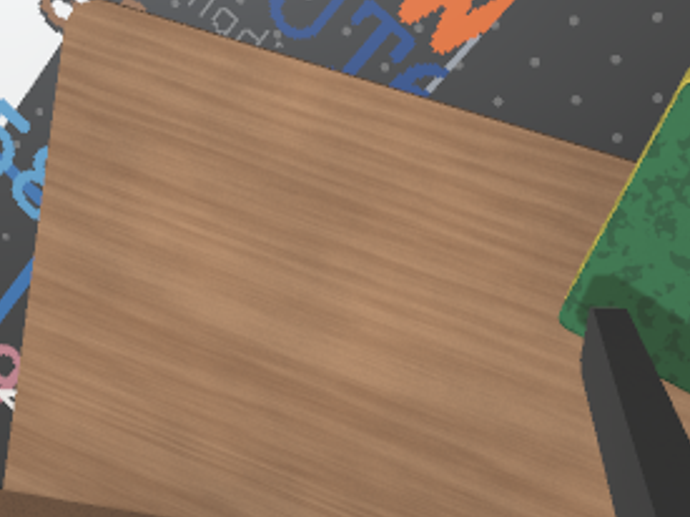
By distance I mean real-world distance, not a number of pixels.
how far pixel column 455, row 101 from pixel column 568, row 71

2.6 cm

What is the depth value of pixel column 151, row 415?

32.2 cm

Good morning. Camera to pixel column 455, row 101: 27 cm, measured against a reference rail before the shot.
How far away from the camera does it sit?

27 cm

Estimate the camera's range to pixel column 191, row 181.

29.7 cm

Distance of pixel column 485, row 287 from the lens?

28 cm

